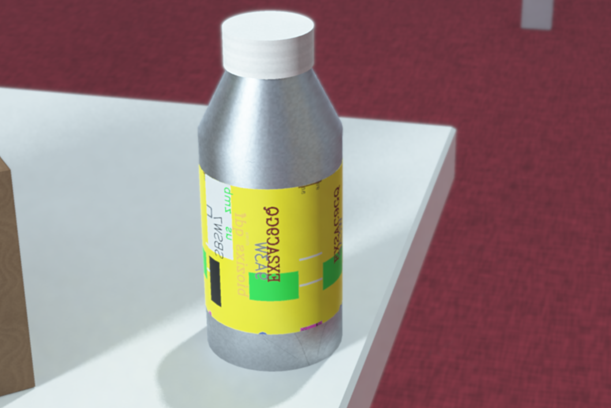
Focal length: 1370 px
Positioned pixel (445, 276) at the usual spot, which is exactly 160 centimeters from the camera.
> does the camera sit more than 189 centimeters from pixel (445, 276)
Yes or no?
No
